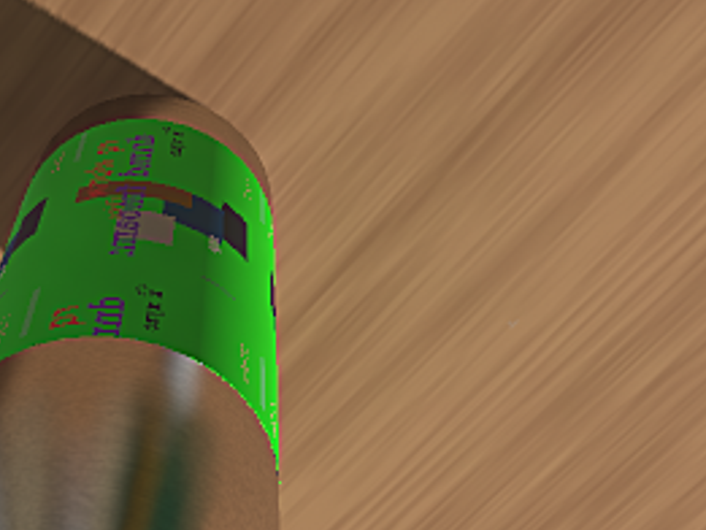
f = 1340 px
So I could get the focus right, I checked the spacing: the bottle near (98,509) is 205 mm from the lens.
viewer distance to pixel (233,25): 337 mm.
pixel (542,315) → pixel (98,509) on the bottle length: 201 mm.
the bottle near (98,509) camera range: 205 mm.
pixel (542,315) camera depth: 382 mm.
